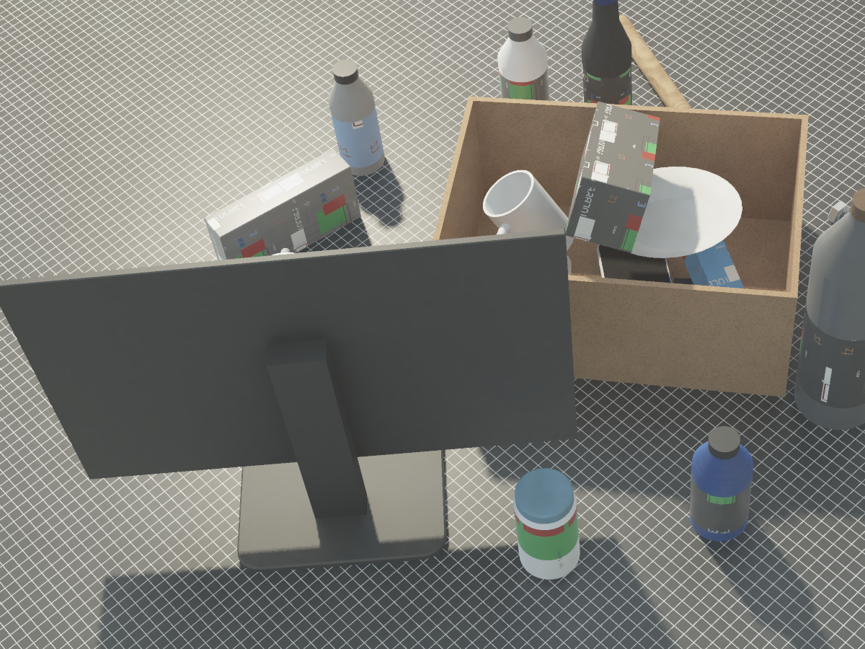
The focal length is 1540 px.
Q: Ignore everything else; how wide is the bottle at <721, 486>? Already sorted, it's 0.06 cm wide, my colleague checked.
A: It looks closer to 0.06 m, so I'd double-check that 0.06 cm.
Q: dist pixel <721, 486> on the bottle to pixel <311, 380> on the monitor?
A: 0.41 m
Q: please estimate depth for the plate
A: 1.69 m
